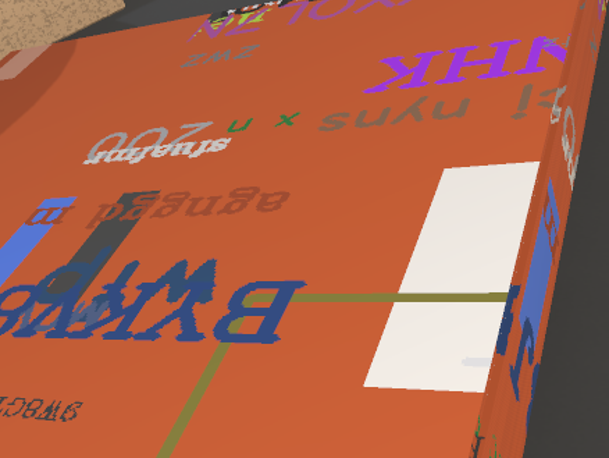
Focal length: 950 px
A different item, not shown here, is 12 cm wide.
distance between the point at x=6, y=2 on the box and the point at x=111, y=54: 8.6 cm
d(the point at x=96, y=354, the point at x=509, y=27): 10.6 cm
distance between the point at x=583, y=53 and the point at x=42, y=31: 20.4 cm
